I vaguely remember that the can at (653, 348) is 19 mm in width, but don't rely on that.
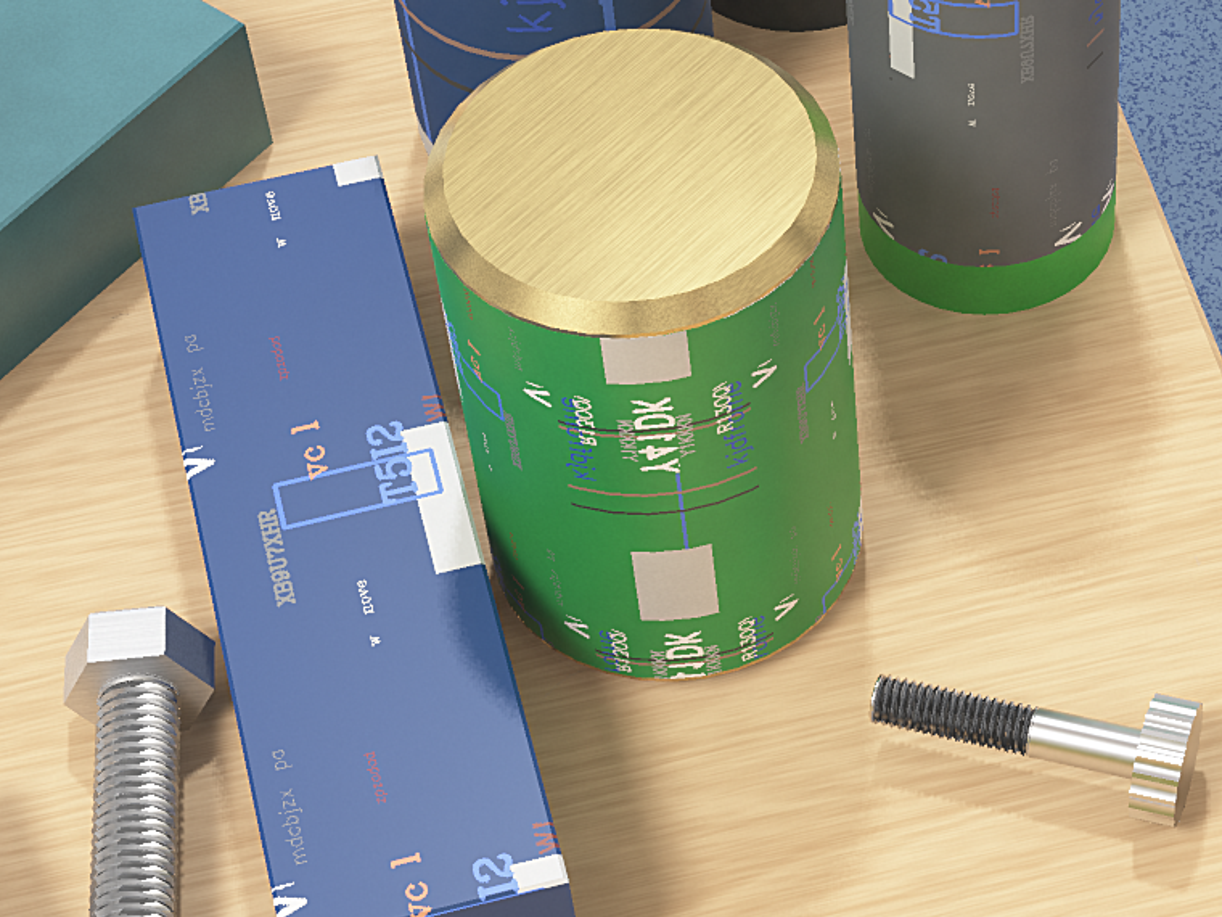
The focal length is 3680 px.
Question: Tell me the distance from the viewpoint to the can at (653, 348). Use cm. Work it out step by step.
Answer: Actual size ≈ 7.2 cm
Edge pixels: (455, 369), (851, 341)
Size in the image = √((851 − 455)² + (369 − 341)²) = 397 px
Depth = focal length × actual size ÷ size in the image = 3680 × 7.2 ÷ 397 = 66.7 cm
